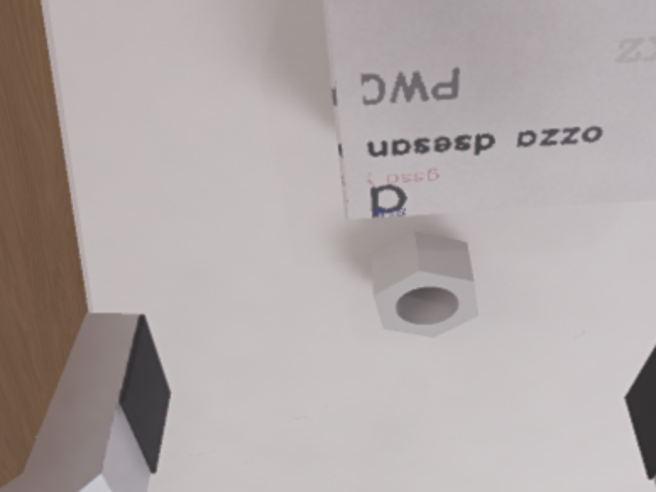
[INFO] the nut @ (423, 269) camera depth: 17.6cm
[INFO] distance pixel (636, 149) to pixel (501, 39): 3.7cm
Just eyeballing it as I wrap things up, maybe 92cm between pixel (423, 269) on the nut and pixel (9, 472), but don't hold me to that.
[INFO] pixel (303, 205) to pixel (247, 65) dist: 4.2cm
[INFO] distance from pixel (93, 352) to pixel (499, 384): 16.8cm
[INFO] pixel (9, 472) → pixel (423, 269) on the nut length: 229.5cm
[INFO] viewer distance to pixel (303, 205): 17.8cm
